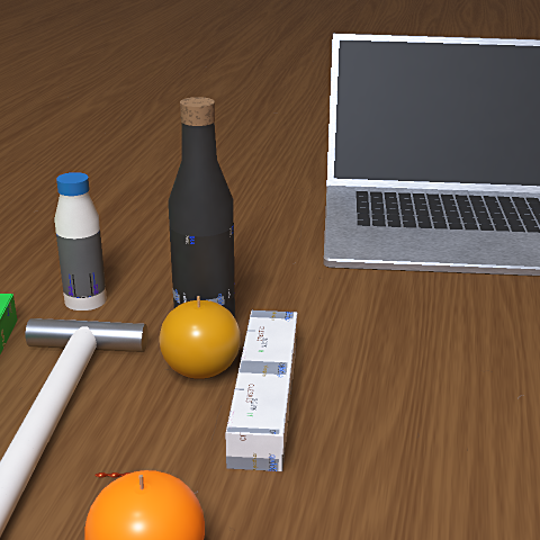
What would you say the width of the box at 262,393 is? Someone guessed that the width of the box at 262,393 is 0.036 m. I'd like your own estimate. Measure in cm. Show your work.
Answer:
Depth ≈ 68.9 cm
Opposite edges: (235, 387), (290, 393)
Apparent span = √((290 - 235)² + (393 - 387)²) = 55 px
Focal length ≈ 840 px
True span = depth · apparent span / focal length = 68.9 · 55 / 840 = 4.5 cm
